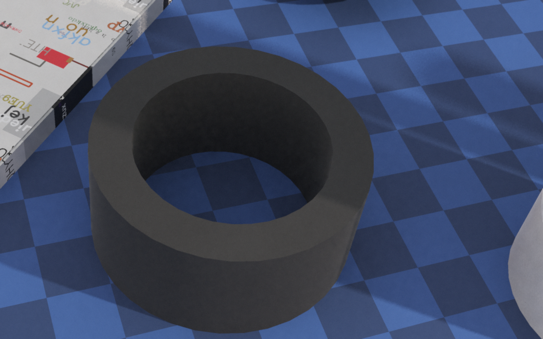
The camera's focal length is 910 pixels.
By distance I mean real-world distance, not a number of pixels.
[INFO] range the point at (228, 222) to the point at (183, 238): 7 centimetres
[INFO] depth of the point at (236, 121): 39 centimetres
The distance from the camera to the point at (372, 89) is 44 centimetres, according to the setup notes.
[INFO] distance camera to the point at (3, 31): 41 centimetres
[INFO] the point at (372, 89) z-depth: 44 centimetres
